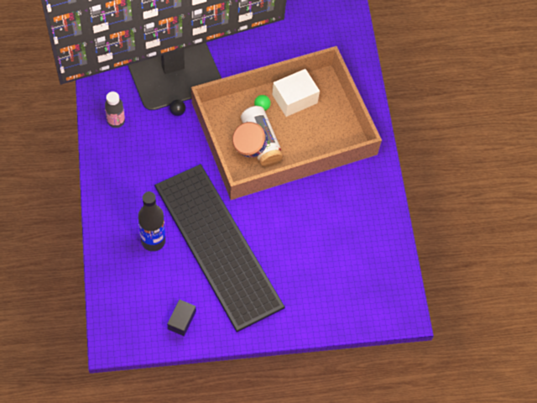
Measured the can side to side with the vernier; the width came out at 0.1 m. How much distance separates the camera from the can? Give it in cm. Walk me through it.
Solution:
Actual span ≈ 10.0 cm (from the question)
Edge pixels: (237, 127), (262, 152)
Apparent span = √((262 − 237)² + (152 − 127)²) = 35 px
Focal length ≈ 1060 px
Distance = focal length × actual span ÷ apparent span = 1060 × 10.0 ÷ 35 = 302.9 cm
